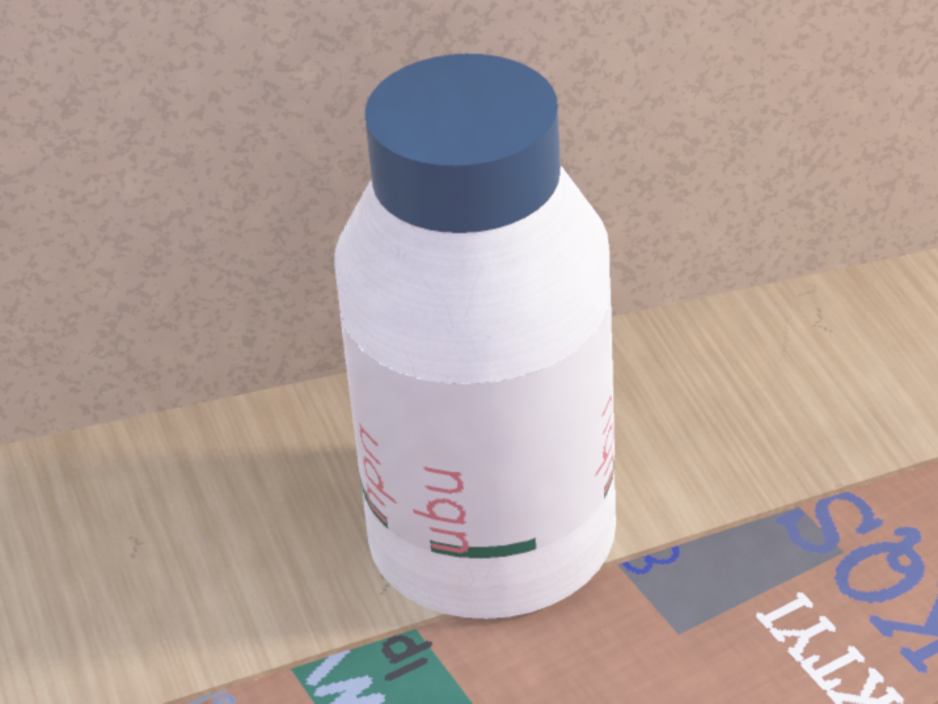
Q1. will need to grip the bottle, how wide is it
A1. 1.7 inches

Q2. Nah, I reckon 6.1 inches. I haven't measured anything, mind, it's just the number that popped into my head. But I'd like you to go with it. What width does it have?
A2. 1.7 inches

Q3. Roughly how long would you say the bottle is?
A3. 3.9 inches

